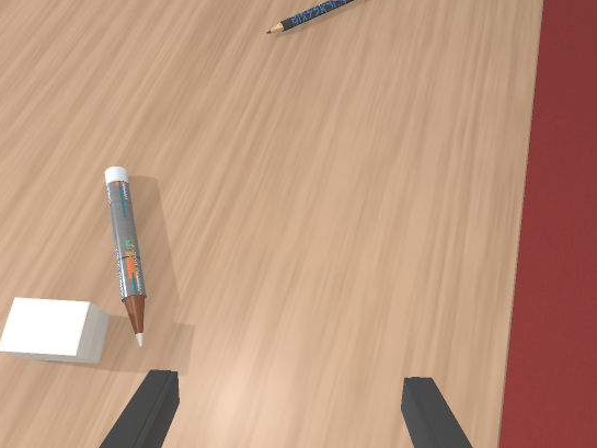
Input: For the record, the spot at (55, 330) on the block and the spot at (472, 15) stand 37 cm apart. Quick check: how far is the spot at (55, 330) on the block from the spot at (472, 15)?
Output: 37 cm.
